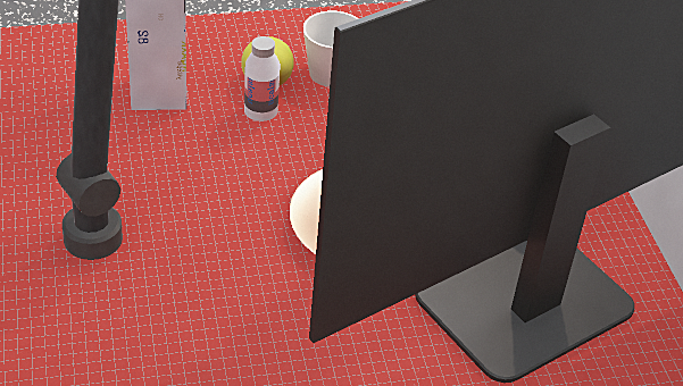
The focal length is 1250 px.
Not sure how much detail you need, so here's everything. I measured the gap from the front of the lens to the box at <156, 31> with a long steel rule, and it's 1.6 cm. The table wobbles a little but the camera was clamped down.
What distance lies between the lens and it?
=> It looks closer to 1.6 m, so I'd double-check that 1.6 cm.
